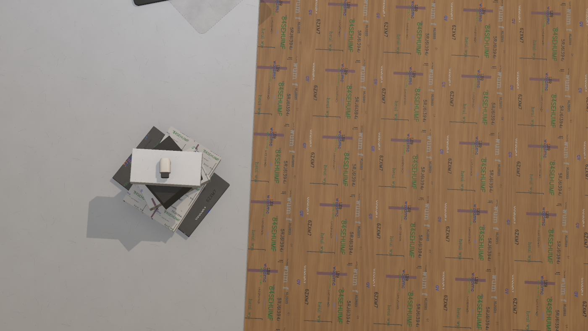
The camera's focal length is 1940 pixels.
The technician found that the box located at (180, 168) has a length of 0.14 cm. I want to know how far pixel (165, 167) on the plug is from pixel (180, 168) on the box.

0.04 m.

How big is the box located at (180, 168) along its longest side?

I think there's been a mix-up: it looks like 0.14 m, not 0.14 cm.

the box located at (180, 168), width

0.07 m.

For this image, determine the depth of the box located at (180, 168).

3.99 m.

